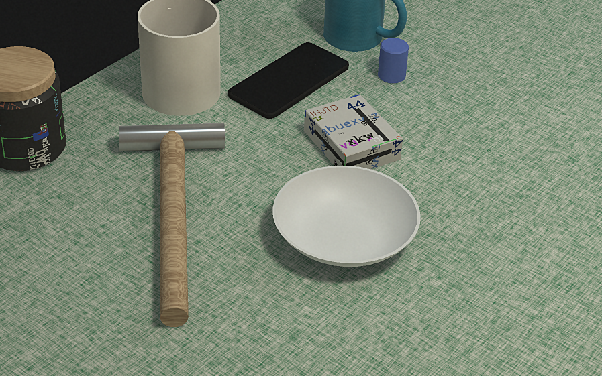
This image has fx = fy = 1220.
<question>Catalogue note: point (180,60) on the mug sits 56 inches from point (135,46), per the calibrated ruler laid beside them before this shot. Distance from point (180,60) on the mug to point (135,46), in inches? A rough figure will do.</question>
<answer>56 inches</answer>
